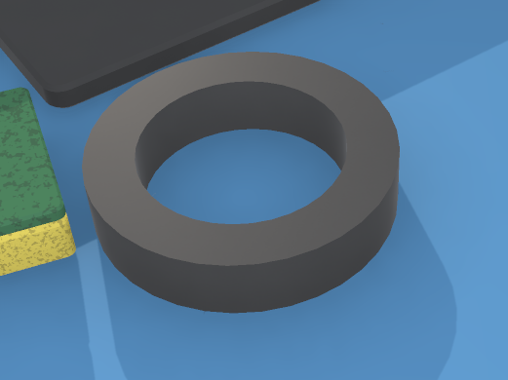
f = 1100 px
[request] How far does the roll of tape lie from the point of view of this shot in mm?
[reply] 357 millimeters, roughly.
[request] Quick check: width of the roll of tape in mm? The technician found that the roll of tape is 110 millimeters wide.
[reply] 110 millimeters wide.
